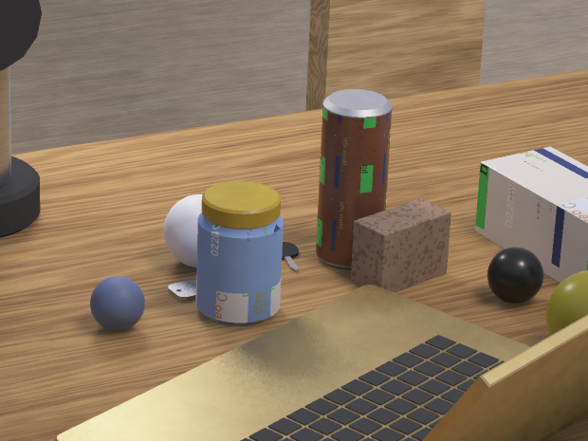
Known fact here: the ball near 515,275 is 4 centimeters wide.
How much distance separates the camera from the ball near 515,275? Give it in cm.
157 centimeters.
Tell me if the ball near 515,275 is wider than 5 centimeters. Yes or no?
No.
